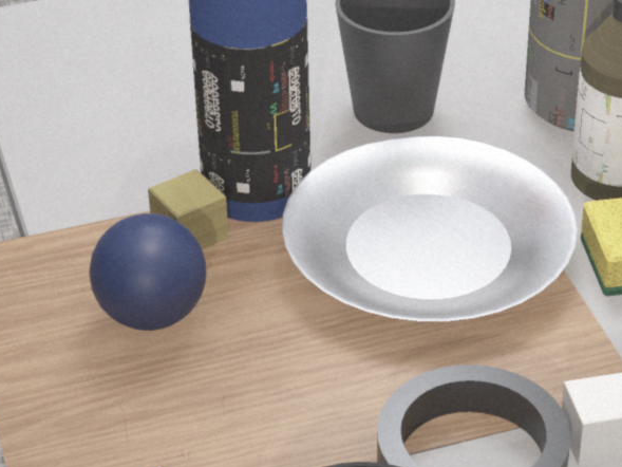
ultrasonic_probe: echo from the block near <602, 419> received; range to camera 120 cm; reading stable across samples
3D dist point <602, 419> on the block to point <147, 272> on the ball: 33.2 cm
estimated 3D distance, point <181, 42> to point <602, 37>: 42.5 cm
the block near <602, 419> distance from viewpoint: 120 cm
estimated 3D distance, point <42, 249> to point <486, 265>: 34.3 cm
